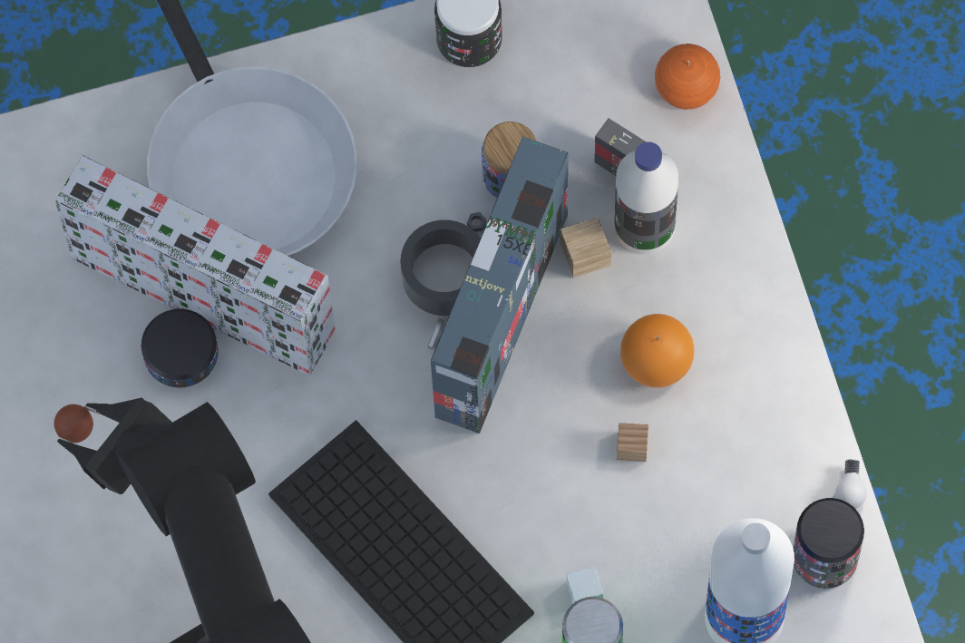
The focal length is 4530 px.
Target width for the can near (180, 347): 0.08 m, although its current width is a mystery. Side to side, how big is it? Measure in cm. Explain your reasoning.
Depth ~ 510.1 cm
Edges: (141, 348), (218, 348)
Size in the image = 218 - 141 = 77 px
Physical size = depth * size in the image / focal length = 510.1 * 77 / 4530 = 8.7 cm
